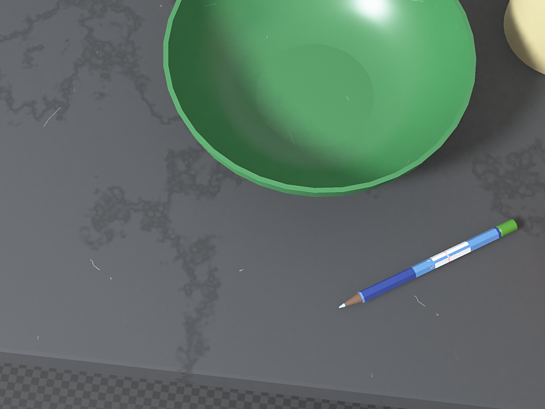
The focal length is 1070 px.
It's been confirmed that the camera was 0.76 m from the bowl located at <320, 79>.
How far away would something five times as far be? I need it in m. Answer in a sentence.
It works out to 3.8 m.
